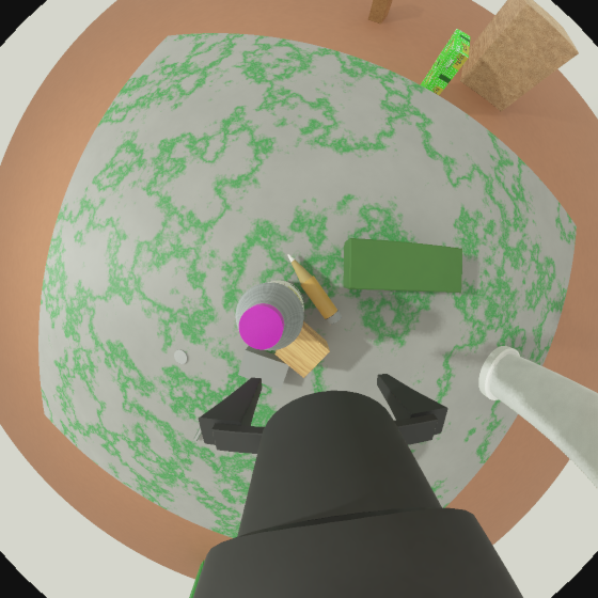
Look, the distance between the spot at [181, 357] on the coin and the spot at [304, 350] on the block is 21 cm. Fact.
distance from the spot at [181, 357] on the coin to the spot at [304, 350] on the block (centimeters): 21
